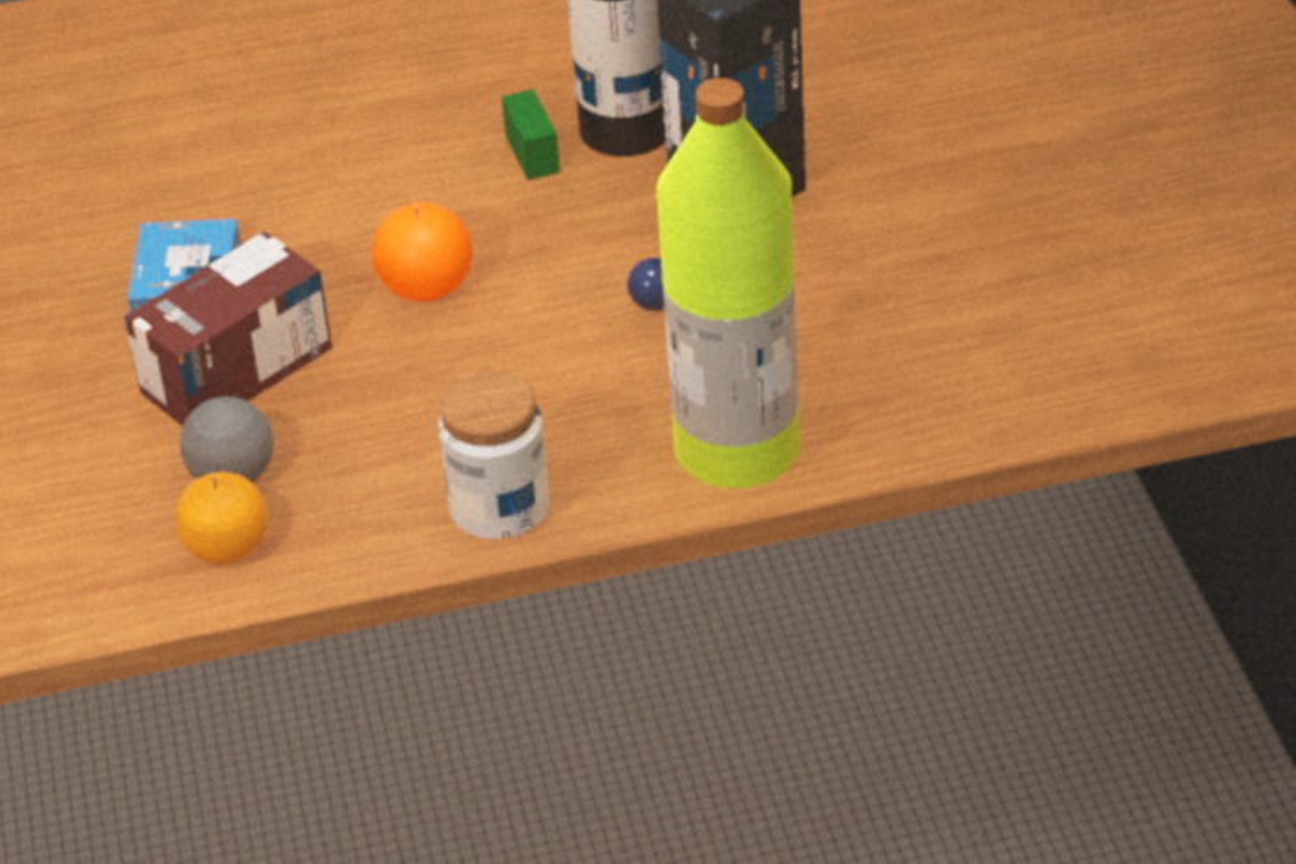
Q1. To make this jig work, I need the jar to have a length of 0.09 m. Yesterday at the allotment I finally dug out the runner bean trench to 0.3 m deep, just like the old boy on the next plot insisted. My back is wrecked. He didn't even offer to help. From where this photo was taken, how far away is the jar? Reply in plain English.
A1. The jar sits about 2.14 m away.

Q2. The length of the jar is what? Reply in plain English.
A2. It's 0.12 m long.

